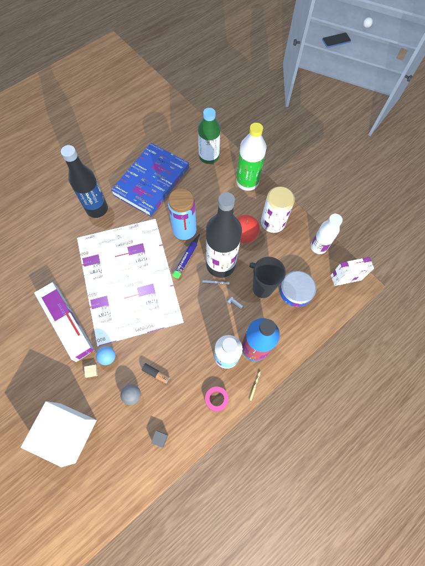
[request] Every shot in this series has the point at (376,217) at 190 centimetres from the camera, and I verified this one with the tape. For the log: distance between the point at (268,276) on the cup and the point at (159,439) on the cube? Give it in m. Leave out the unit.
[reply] 0.45
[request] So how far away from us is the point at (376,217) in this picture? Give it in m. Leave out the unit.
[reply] 1.9
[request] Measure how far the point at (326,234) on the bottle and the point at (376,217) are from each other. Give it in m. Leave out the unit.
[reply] 1.137
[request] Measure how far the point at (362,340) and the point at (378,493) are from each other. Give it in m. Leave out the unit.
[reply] 0.595
